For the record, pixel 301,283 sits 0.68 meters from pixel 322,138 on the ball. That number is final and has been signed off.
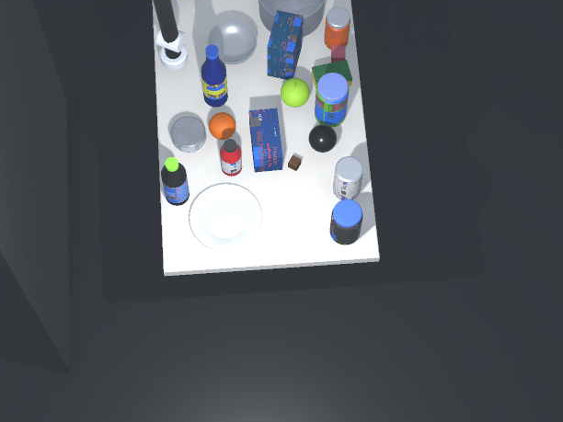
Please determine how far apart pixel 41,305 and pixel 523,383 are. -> 1.13 meters
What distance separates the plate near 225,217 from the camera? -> 2.39 meters
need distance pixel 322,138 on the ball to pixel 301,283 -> 0.68 meters
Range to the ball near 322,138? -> 2.4 meters
